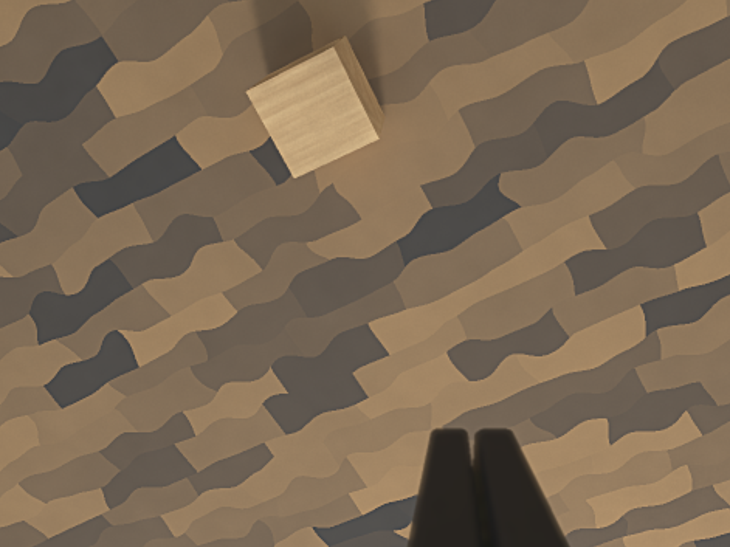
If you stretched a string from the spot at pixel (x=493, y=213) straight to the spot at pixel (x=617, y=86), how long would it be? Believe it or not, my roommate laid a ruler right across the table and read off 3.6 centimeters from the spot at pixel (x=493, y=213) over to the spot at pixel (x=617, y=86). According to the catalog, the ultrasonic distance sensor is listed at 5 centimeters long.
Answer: 3.6 centimeters
